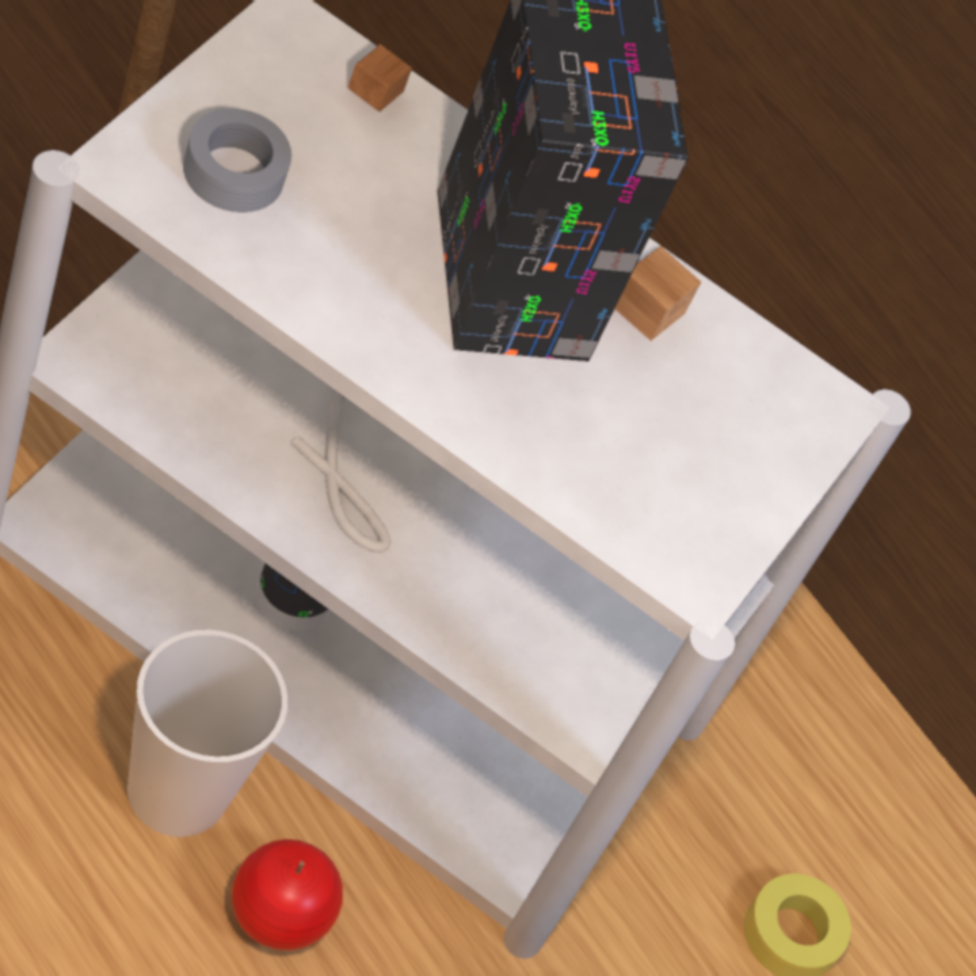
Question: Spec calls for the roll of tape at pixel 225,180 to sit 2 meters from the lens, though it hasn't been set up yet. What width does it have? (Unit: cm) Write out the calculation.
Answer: Depth ≈ 135.2 cm
Edge pixels: (187, 143), (284, 176)
Size in pixels = sqrt((284 - 187)^2 + (176 - 143)^2) = 102 px
Focal length ≈ 2790 px
True size = depth * size in pixels / focal length = 135.2 * 102 / 2790 = 4.9 cm
